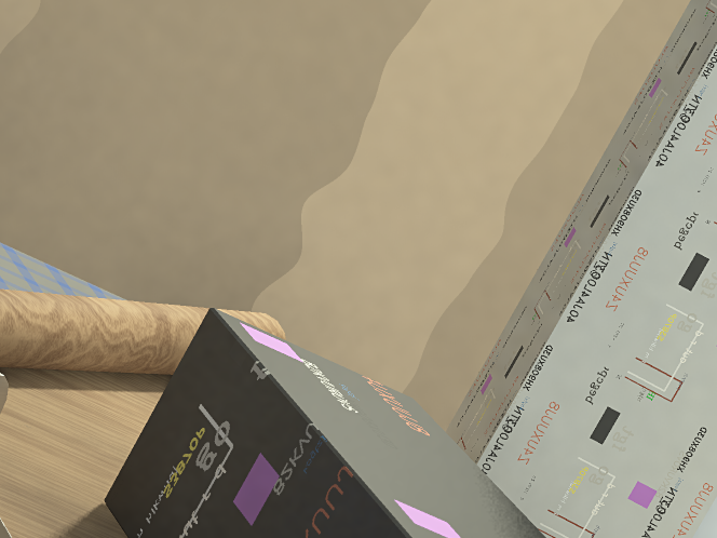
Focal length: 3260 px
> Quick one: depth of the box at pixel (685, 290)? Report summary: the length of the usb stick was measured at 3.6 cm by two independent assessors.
100.8 cm
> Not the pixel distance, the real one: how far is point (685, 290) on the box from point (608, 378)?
3.6 cm
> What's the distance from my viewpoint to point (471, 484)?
88.5 cm
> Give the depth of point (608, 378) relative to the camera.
101.2 cm
